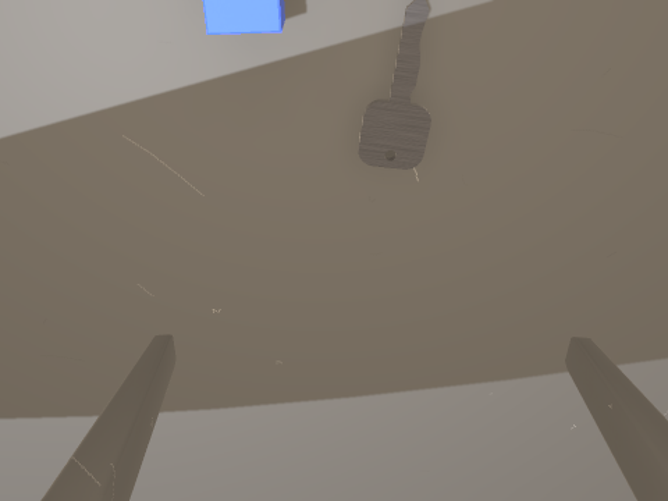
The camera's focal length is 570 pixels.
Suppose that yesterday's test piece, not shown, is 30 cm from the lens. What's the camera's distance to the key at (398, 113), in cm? 19.3
